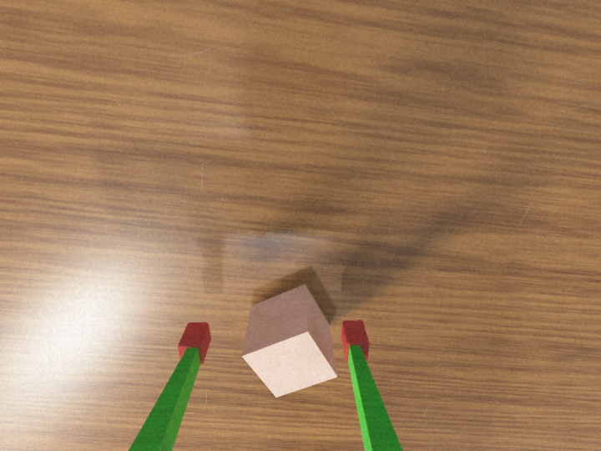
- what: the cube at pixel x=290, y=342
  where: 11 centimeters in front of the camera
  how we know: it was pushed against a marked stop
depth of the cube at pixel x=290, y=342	11 centimeters
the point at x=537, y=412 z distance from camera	18 centimeters
